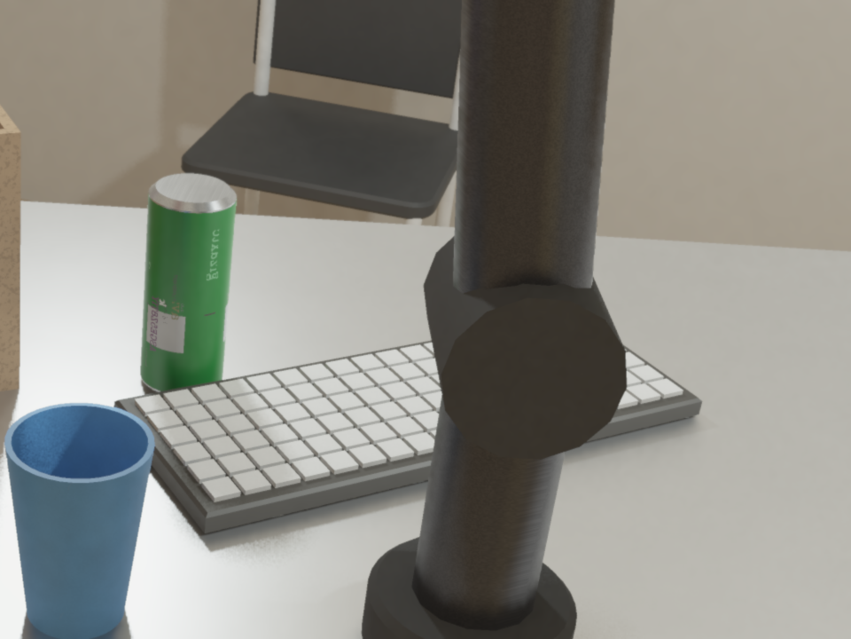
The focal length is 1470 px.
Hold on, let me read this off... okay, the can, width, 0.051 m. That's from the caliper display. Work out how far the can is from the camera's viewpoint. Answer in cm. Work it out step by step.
Real size ≈ 5.1 cm, as given
Opposite edges: (144, 281), (228, 285)
Size in the image = √((228 - 144)² + (285 - 281)²) = 84 px
Depth = focal length · real size / size in the image = 1470 · 5.1 / 84 = 89.2 cm
